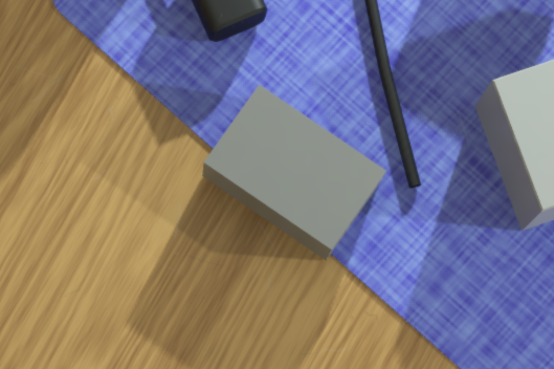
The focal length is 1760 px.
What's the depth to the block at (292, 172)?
893 mm
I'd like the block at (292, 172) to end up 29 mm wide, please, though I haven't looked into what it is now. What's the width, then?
54 mm
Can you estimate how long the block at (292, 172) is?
79 mm
